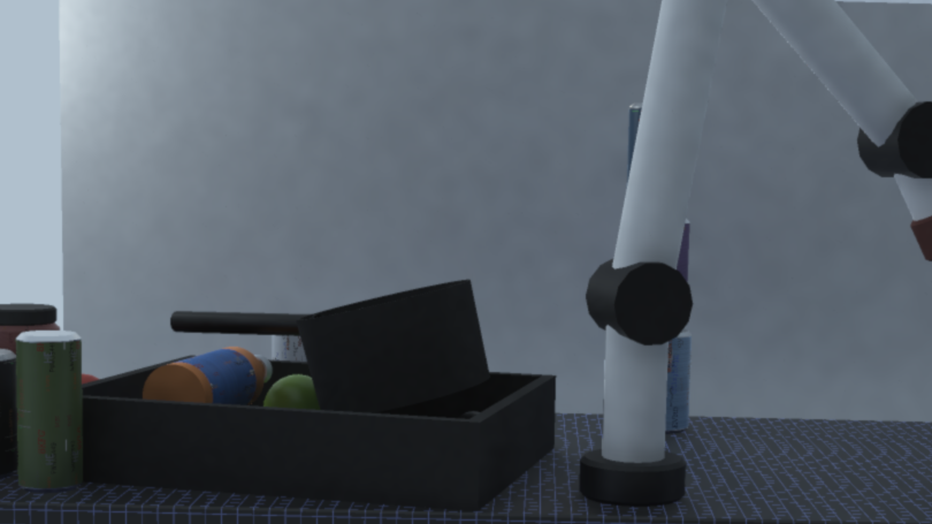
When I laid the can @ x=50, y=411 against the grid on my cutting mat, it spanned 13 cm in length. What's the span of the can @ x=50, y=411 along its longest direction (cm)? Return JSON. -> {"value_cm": 13}
